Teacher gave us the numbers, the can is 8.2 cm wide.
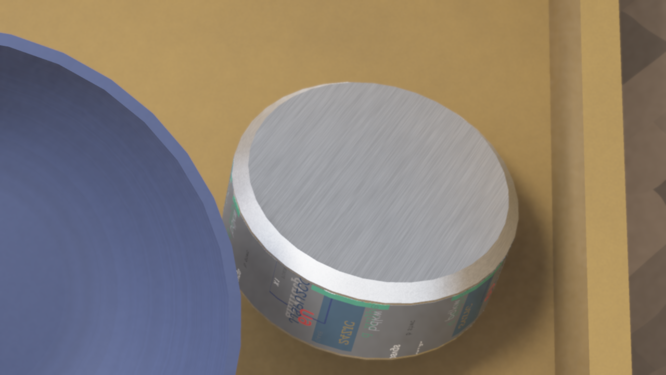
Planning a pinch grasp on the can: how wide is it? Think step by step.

Real size ≈ 8.2 cm (from the question)
Answer: 8.2 cm
